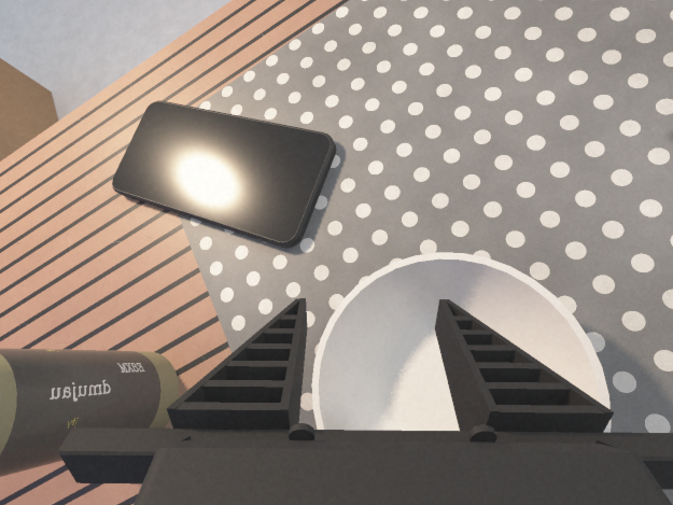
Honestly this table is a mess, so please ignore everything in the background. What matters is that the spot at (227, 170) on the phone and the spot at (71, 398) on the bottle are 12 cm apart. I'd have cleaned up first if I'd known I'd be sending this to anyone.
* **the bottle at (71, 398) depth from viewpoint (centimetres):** 13.4
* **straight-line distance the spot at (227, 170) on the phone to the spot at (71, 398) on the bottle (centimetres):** 12
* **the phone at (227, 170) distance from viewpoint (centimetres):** 20.2
